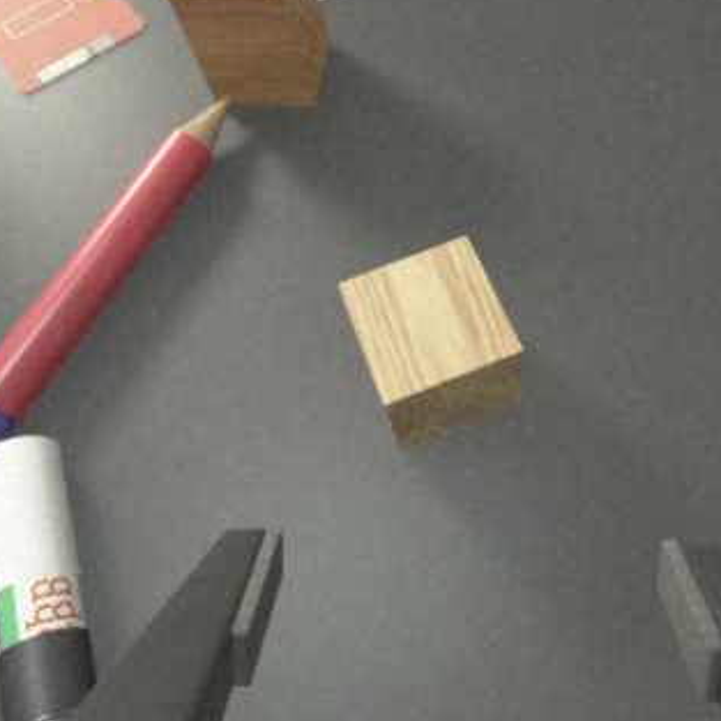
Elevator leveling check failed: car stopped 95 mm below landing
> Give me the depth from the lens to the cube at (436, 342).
206 mm
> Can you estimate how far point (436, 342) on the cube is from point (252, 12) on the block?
127 mm
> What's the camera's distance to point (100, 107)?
308 mm
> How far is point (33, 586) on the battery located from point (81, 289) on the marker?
86 mm
